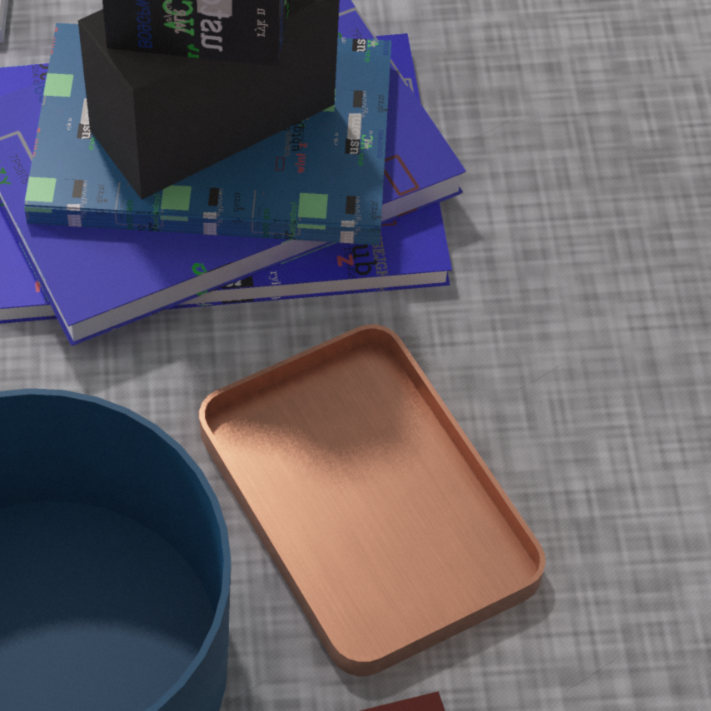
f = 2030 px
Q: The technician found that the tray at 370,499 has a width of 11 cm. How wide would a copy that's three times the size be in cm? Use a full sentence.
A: Going by the figure you gave, it's 33 cm.
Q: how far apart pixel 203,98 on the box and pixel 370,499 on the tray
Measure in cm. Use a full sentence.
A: The Euclidean distance from pixel 203,98 on the box to pixel 370,499 on the tray measures 20 cm.
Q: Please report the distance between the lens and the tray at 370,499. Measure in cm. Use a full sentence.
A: The z-distance from the camera to the tray at 370,499 is 94 cm.
